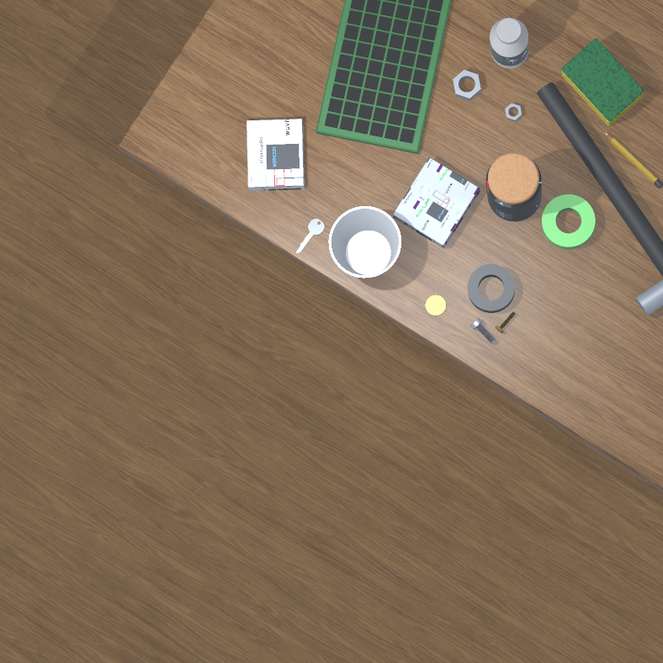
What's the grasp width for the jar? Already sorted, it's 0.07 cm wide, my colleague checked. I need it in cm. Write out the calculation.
0.07 cm can't be right, so I'll go by the picture.
Depth ≈ 466.3 cm
Opposite edges: (486, 186), (541, 186)
Span in pixels = 541 - 486 = 55 px
Focal length ≈ 3860 px
Real span = depth × span in pixels / focal length = 466.3 × 55 / 3860 = 6.6 cm
